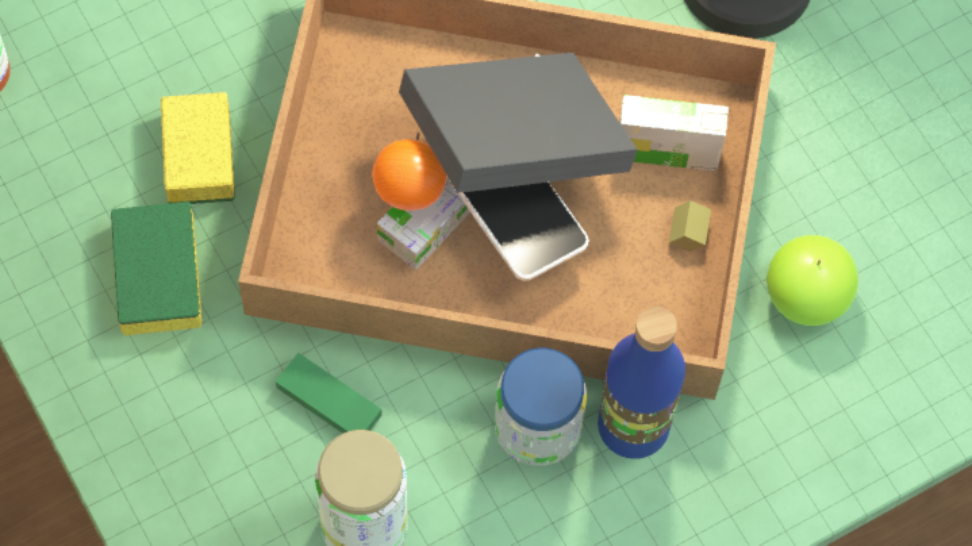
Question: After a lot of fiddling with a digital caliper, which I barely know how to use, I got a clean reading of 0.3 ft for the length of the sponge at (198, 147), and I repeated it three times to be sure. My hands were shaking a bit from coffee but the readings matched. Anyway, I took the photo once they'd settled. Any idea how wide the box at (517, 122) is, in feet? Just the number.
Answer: 0.5

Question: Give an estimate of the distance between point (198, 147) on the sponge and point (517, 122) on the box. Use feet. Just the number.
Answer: 0.9

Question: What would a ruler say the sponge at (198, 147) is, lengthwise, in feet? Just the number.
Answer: 0.3

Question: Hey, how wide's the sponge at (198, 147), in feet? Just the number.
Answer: 0.2

